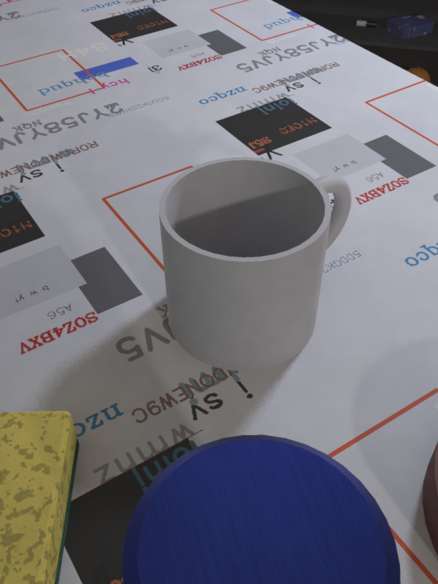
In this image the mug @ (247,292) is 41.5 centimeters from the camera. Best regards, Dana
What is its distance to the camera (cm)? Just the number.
41.5
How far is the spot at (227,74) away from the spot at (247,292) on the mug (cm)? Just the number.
47.6
